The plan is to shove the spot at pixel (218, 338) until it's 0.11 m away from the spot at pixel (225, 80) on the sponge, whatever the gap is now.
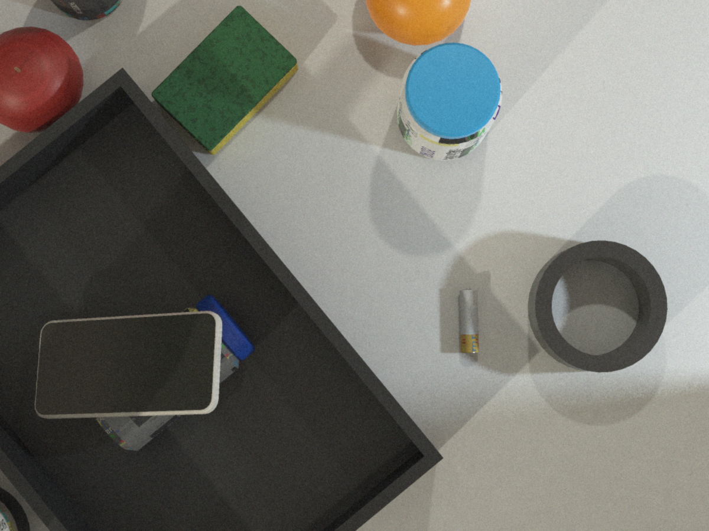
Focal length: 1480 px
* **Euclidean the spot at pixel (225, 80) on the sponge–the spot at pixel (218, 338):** 0.213 m.
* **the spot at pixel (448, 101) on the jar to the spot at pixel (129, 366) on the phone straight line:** 0.307 m.
